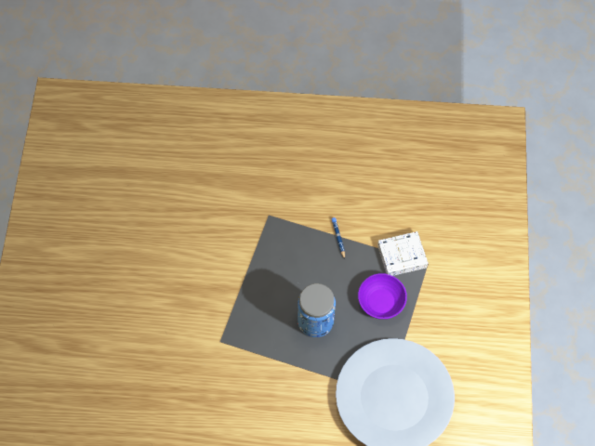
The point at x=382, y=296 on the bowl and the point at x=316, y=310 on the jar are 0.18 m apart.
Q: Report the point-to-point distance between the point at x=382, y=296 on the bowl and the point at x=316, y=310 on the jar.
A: 0.18 m
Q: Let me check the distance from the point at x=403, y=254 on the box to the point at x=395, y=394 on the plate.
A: 0.27 m
